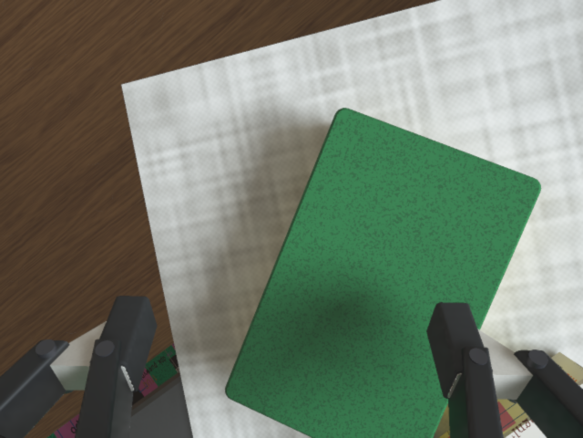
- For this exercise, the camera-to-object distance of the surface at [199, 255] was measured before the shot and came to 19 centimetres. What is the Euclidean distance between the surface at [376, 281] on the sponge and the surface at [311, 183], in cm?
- about 4.1 centimetres
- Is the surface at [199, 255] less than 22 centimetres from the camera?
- yes
